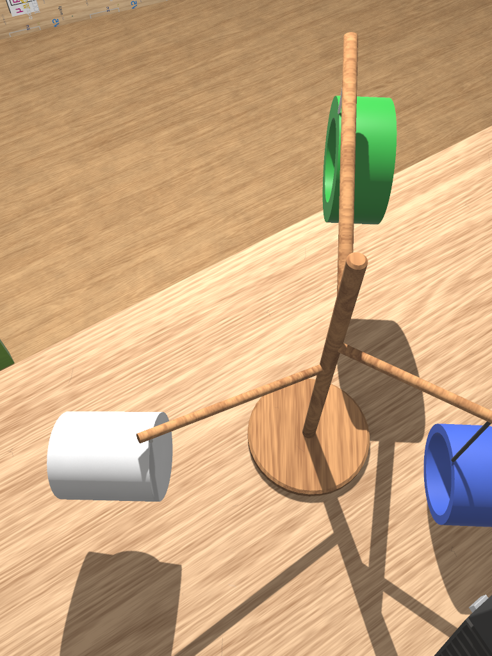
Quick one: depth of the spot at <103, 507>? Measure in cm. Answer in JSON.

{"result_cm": 62.8}

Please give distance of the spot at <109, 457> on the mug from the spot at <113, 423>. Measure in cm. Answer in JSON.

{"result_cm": 2.8}

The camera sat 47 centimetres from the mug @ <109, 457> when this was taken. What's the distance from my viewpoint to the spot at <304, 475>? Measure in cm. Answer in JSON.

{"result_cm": 64.5}

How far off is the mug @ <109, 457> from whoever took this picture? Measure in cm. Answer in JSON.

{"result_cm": 47}

